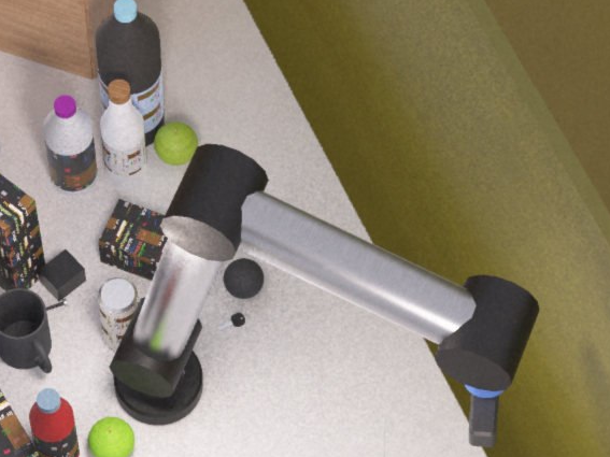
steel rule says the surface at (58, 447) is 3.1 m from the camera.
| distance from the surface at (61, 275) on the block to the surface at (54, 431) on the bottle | 0.29 m |
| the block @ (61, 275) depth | 3.27 m |
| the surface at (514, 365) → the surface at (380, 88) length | 0.77 m |
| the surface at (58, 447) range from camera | 3.1 m |
